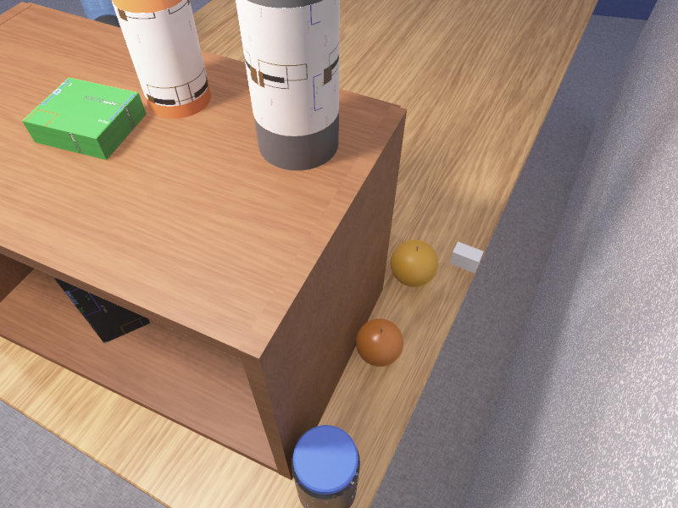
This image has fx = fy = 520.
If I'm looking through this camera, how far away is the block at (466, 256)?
Around 0.789 meters
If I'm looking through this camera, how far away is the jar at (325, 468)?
Around 0.508 meters
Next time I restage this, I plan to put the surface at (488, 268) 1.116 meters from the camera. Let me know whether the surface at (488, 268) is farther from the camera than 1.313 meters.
Yep
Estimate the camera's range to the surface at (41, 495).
Around 1.27 meters
